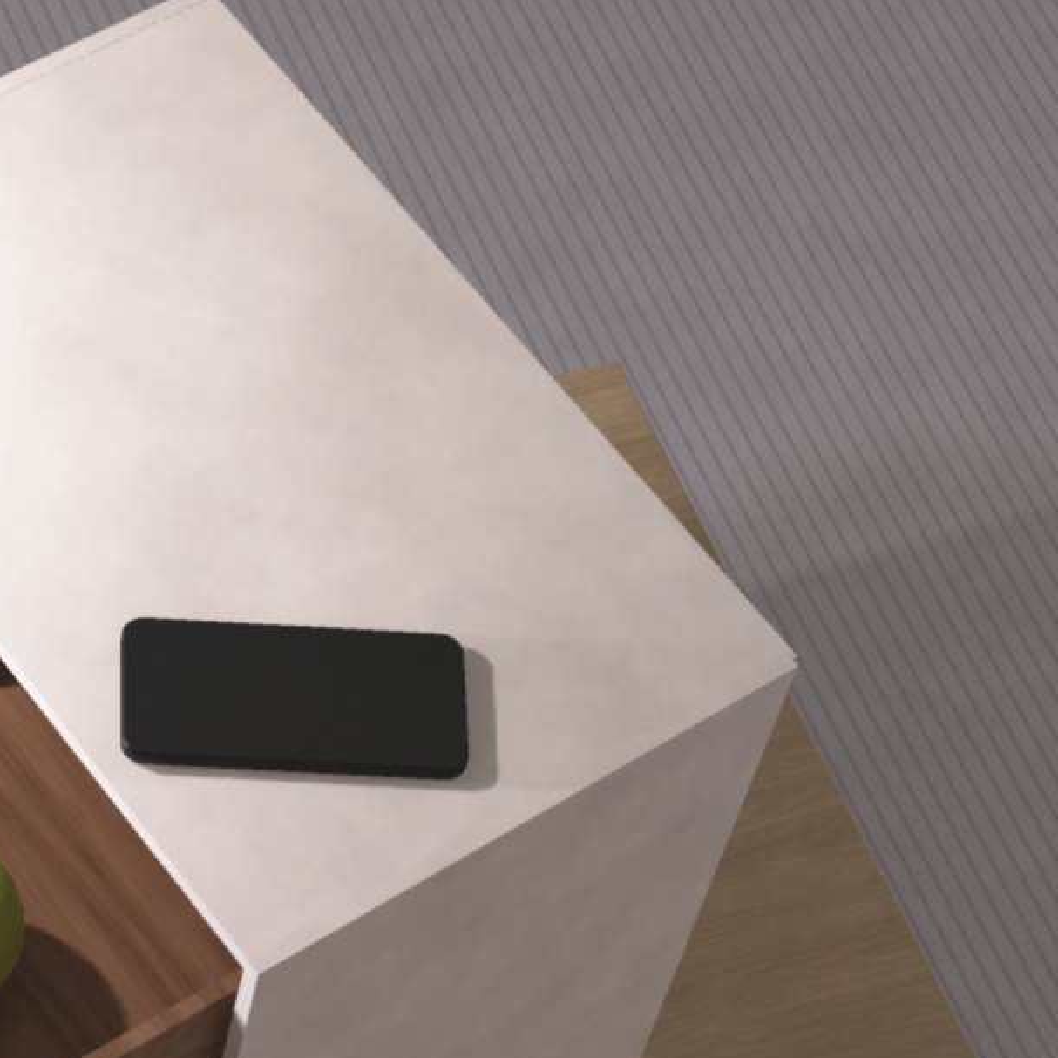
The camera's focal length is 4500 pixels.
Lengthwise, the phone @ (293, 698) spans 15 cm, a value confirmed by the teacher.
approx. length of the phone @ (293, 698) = 15 cm
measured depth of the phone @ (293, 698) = 194 cm
